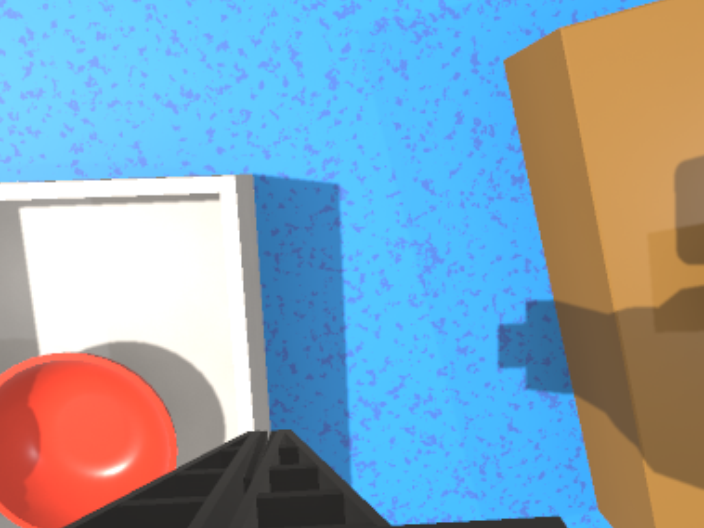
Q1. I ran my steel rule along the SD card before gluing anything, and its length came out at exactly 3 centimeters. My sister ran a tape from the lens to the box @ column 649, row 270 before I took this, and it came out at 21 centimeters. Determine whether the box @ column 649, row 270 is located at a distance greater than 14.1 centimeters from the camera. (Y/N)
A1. Y

